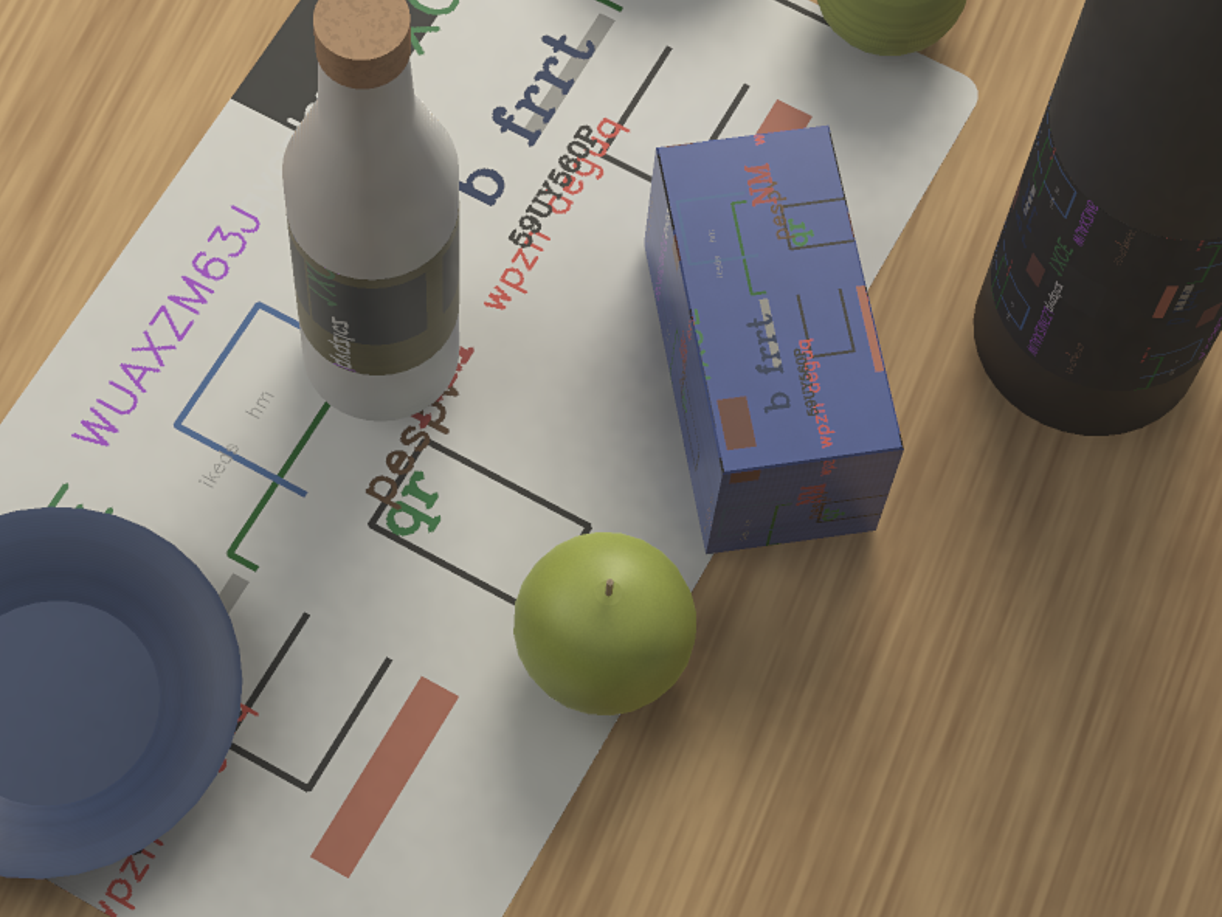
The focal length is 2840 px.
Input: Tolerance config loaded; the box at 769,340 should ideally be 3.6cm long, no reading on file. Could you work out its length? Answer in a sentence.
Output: I'd put the box at 769,340 at 15cm.
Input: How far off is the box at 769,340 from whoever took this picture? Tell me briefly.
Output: Maybe 100.7cm.
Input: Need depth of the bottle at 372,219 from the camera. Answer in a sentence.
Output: The bottle at 372,219 sits about 94cm away.
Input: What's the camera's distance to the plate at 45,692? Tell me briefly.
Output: About 102.8cm.
